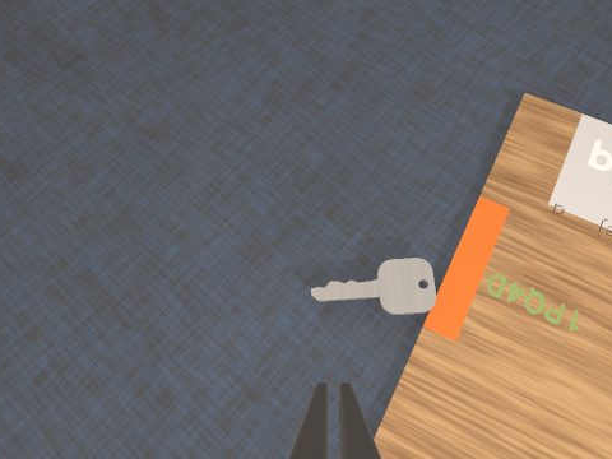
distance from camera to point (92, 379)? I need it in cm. 19.3 cm
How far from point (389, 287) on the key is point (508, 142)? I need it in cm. 9.3 cm
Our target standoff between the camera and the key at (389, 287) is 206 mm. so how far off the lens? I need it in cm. 18.9 cm
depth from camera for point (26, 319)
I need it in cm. 20.5 cm
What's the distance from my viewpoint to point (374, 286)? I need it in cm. 19 cm
